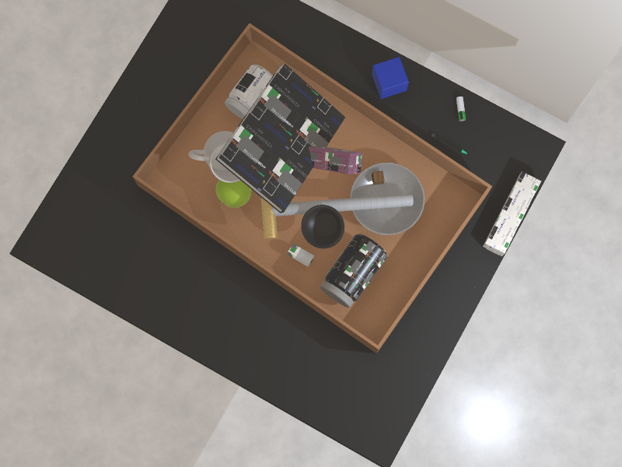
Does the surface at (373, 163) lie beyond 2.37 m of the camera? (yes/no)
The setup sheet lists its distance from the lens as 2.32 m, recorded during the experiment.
No.
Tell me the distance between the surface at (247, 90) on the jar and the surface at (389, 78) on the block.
0.28 m.
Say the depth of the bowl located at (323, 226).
2.24 m.
